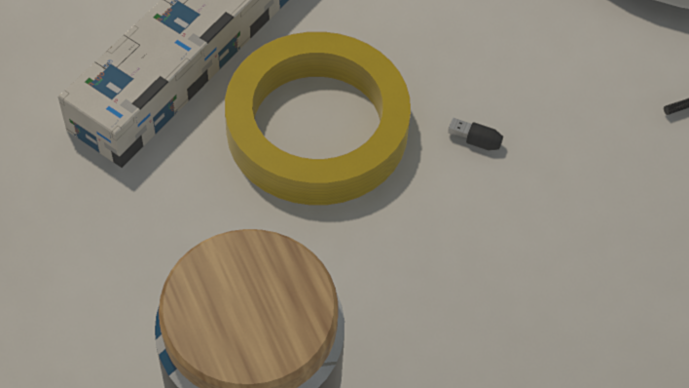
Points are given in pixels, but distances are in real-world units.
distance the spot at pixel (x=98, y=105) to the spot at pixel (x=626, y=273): 31 centimeters.
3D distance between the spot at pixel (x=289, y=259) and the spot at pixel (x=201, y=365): 6.2 centimeters.
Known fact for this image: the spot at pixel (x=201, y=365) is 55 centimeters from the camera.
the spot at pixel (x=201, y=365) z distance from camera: 55 centimeters.
